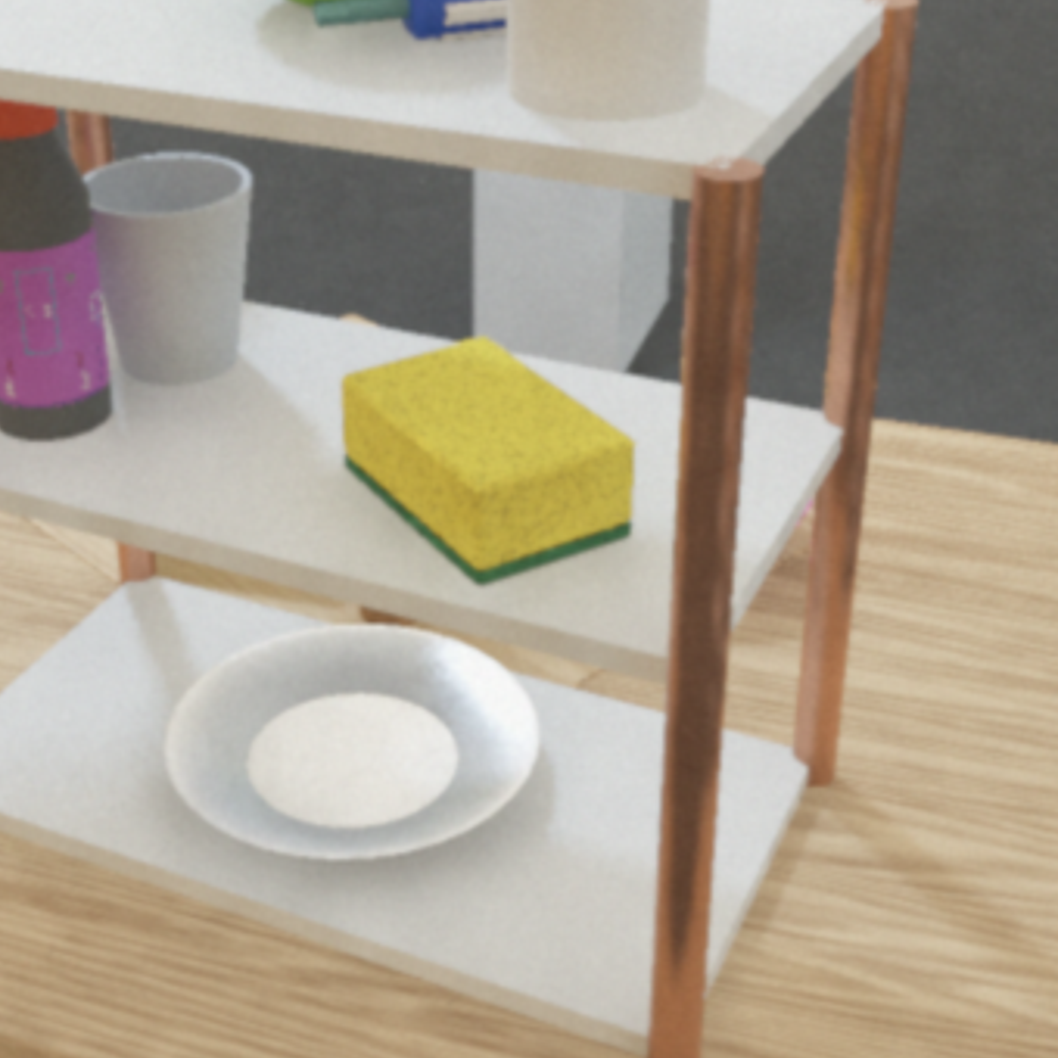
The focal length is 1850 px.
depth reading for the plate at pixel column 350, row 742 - 801 mm
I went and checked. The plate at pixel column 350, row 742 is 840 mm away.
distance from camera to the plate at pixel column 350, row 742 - 840 mm
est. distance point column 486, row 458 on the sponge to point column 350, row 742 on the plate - 243 mm
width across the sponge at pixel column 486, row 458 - 75 mm
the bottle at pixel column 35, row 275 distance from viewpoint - 716 mm
